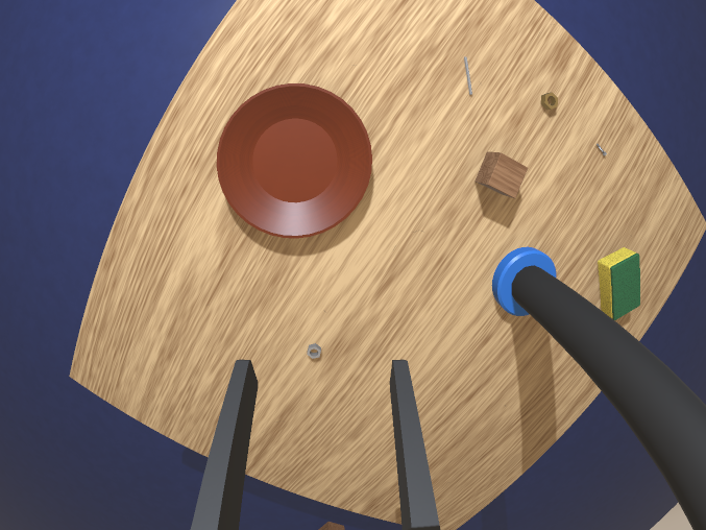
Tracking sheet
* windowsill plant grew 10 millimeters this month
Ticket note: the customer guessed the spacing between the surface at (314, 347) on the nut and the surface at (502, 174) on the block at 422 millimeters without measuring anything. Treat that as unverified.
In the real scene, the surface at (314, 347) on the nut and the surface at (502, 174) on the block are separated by 300 millimeters, point to point.
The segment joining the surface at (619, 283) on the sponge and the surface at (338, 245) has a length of 396 millimeters.
